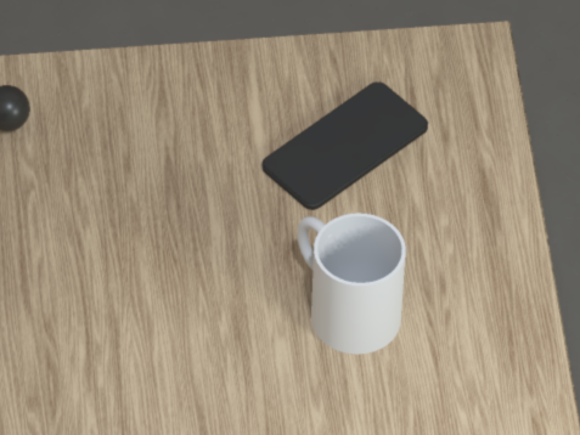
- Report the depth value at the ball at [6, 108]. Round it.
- ~4.5 meters
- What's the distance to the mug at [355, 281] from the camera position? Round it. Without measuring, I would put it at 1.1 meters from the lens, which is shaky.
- ~4.4 meters
